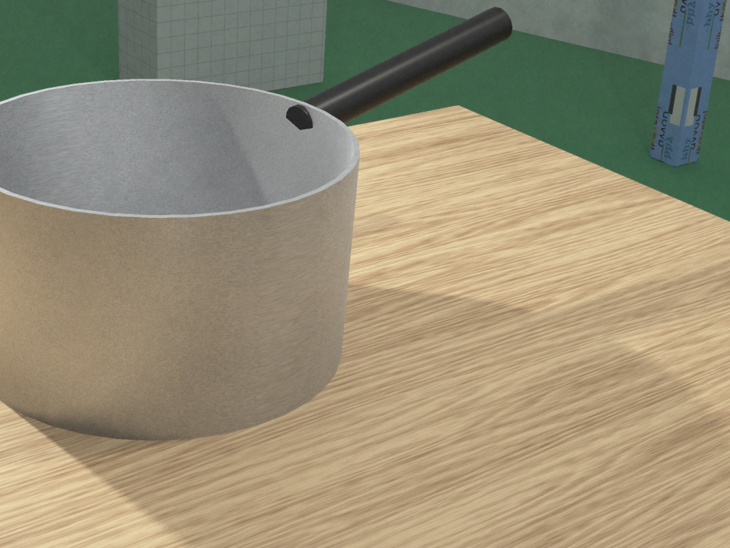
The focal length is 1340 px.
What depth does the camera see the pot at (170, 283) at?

about 23 inches

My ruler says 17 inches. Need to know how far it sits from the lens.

17 inches

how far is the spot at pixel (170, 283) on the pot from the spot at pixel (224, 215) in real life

about 1 inch

